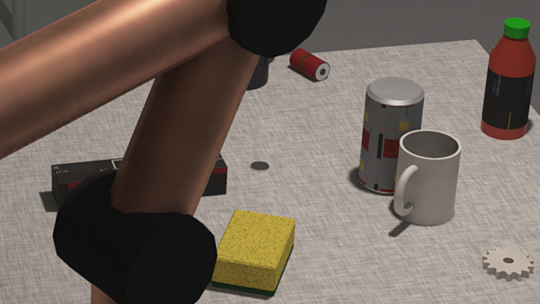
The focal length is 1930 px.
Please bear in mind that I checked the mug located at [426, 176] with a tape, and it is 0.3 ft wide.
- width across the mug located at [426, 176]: 0.3 ft
